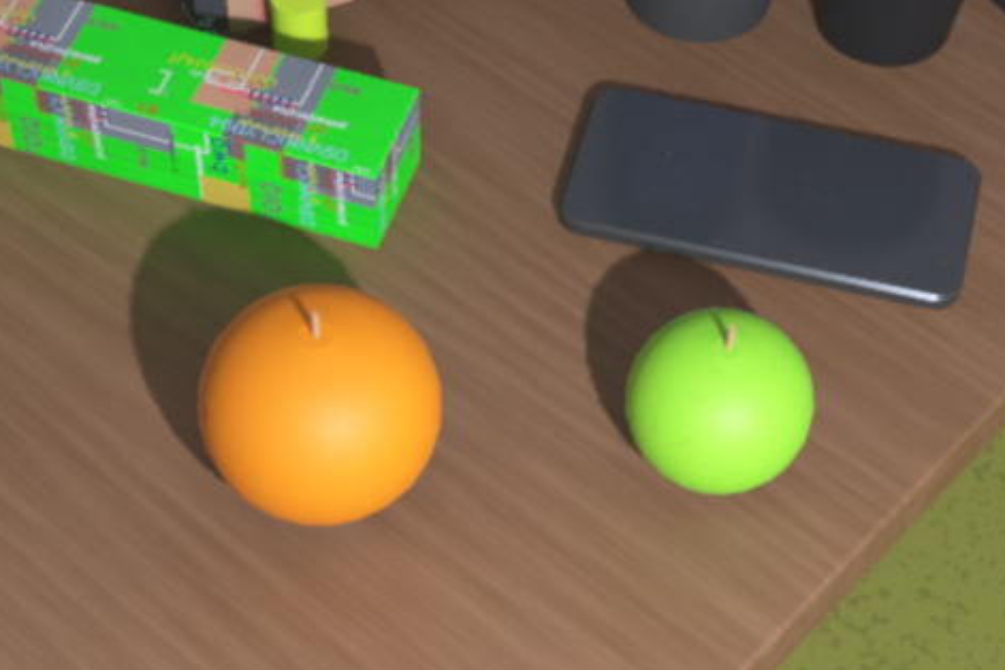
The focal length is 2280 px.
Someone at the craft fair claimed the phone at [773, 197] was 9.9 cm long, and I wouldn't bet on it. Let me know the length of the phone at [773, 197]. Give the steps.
Depth ≈ 84.0 cm
Endpoints: (575, 155), (970, 238)
Size in the image = √((970 − 575)² + (238 − 155)²) = 404 px
Actual size = depth × size in the image ÷ focal length = 84.0 × 404 ÷ 2280 = 14.9 cm
